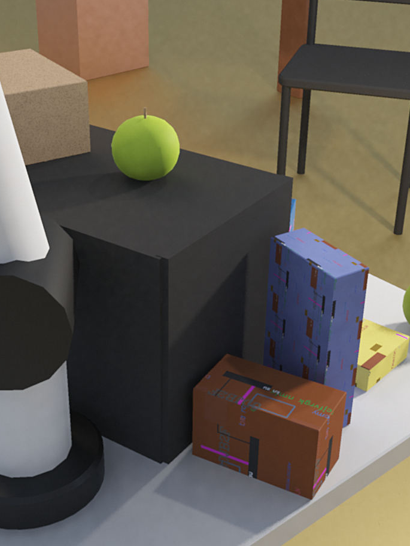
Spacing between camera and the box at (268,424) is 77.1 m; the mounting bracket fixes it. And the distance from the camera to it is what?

That 77.1 m doesn't fit this picture. I'd estimate 77.1 centimeters.

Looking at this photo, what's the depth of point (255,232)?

~83.4 centimeters

